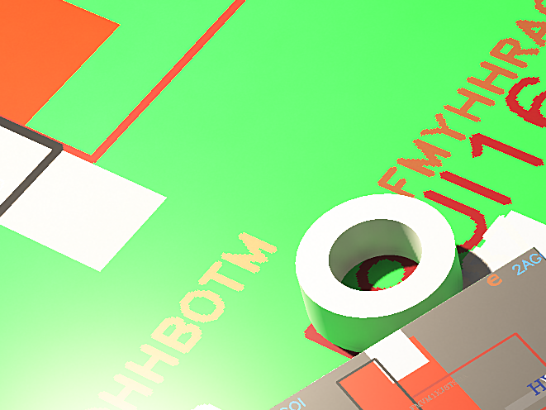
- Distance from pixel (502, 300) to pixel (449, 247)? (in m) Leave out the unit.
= 0.088
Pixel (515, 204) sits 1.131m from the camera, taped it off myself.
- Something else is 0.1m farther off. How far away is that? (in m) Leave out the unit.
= 1.231
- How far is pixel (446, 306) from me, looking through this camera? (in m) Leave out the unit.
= 1.015
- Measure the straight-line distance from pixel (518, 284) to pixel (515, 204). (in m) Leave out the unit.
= 0.118
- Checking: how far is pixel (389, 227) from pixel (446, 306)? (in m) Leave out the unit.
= 0.103
